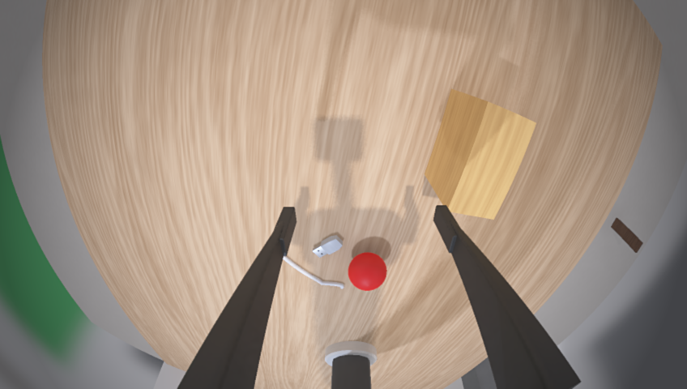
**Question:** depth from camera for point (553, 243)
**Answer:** around 26.2 centimetres

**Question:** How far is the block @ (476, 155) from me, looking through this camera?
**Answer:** around 14.2 centimetres

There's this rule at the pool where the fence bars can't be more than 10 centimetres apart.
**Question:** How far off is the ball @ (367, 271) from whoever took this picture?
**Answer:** around 22.9 centimetres

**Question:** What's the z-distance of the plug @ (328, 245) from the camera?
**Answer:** around 24.6 centimetres

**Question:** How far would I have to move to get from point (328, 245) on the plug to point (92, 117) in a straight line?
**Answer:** around 31.6 centimetres

